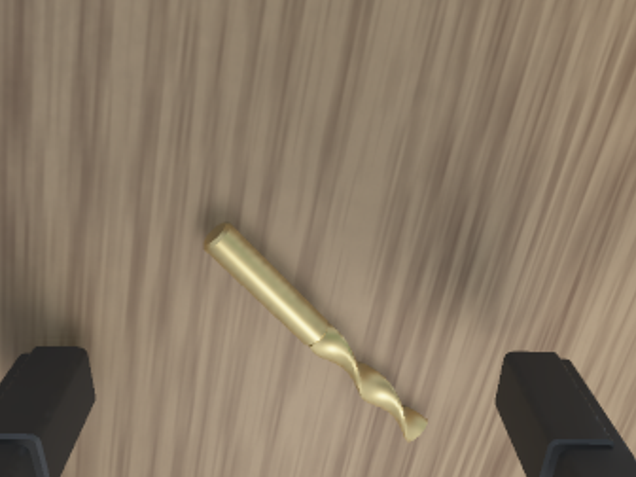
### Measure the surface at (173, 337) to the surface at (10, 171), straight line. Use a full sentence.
The segment joining the surface at (173, 337) and the surface at (10, 171) has a length of 40 mm.

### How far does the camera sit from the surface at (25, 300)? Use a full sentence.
Seen from the camera, the surface at (25, 300) lies at a depth of 101 mm.

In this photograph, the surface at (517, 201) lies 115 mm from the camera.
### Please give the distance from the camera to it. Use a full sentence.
Seen from the camera, the surface at (517, 201) lies at a depth of 115 mm.

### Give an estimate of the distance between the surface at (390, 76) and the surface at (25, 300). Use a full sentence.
Going straight from the surface at (390, 76) to the surface at (25, 300) covers 73 mm.

